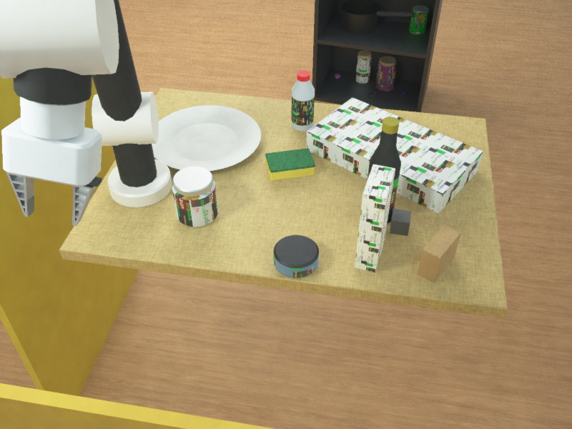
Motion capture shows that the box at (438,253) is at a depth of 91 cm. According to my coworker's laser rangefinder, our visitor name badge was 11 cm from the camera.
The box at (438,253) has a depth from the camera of 91 cm.
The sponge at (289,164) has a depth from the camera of 112 cm.
